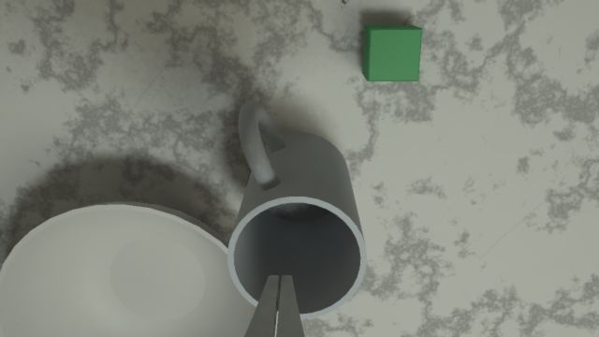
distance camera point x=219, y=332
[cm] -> Approximately 35.8 cm.
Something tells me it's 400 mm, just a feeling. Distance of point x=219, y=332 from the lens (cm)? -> Approximately 35.8 cm.
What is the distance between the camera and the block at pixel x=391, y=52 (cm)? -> Approximately 27.7 cm.
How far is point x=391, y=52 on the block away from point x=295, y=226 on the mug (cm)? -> Approximately 13.1 cm.
